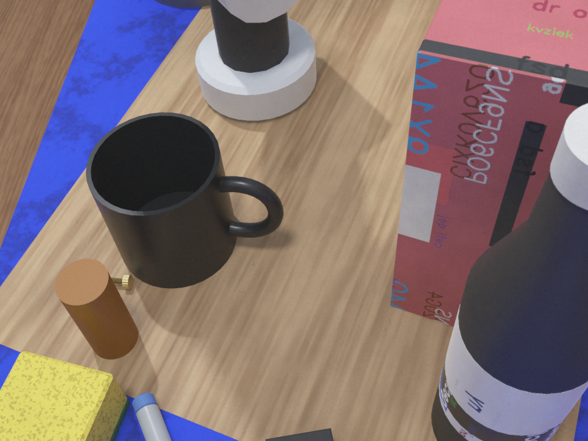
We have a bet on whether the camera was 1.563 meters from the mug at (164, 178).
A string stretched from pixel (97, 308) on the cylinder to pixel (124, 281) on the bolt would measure 0.071 meters.
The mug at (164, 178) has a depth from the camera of 0.481 meters.
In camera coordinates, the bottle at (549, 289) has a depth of 0.242 meters.
